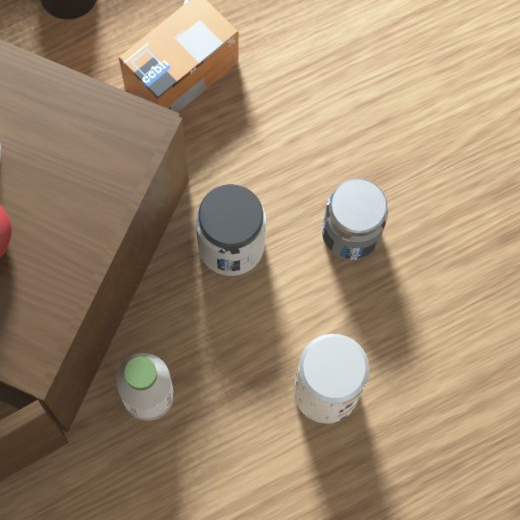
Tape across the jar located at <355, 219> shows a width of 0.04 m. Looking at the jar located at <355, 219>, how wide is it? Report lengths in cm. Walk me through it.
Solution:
Actual span = 4.0 cm (your figure)
Answer: 4.0 cm
